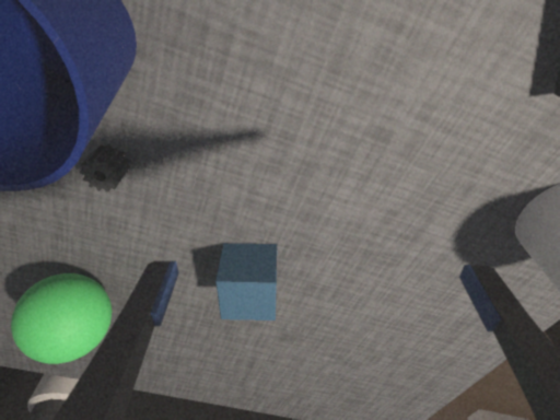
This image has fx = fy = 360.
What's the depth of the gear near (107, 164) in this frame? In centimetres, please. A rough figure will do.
21 cm.
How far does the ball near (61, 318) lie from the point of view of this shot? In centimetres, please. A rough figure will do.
25 cm.
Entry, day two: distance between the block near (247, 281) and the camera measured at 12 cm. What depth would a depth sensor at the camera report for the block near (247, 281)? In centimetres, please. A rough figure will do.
12 cm.
